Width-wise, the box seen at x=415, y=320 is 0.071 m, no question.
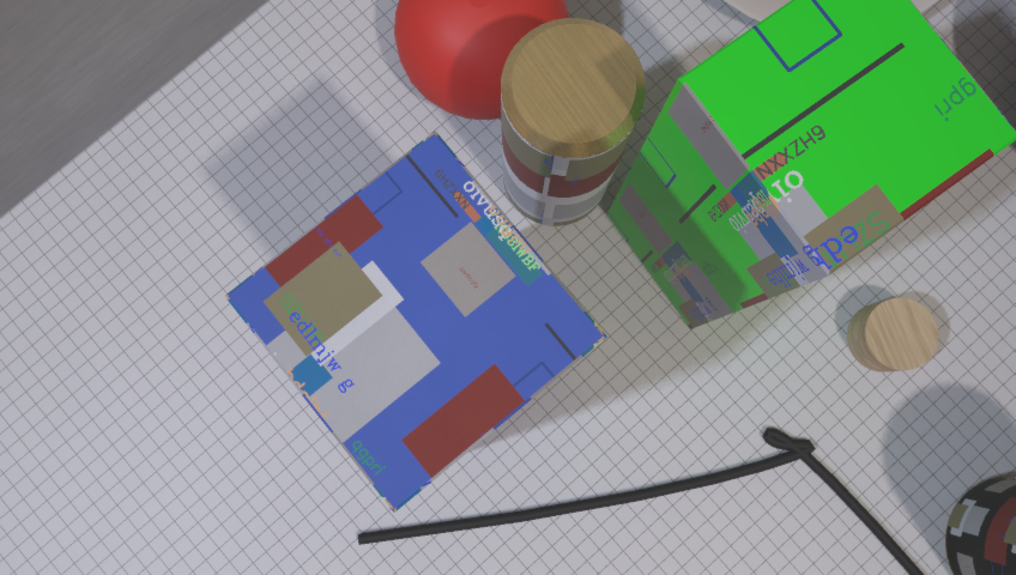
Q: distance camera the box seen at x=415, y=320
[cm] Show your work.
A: Physical span ~ 7.1 cm (given)
Edges: (309, 404), (518, 231)
Span in the image = sqrt((518 - 309)**2 + (404 - 231)**2) = 271 px
Focal length ~ 880 px
Depth = focal length * physical span / span in the image = 880 * 7.1 / 271 = 23.1 cm
